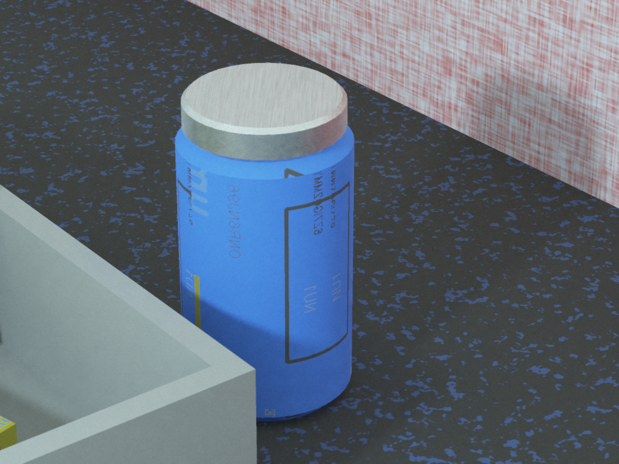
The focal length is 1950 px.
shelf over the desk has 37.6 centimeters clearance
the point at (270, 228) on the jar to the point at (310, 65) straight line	39.2 centimeters
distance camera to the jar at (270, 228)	77.2 centimeters
